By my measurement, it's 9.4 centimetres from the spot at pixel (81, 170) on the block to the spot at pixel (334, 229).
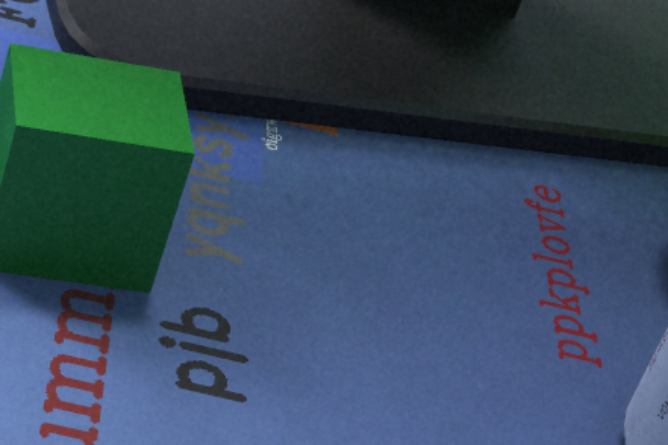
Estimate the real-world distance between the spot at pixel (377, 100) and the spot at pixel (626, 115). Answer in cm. around 8.4 centimetres
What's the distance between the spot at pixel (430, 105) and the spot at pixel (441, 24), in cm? around 5 centimetres
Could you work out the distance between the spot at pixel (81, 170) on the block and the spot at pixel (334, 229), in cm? 9.4 centimetres
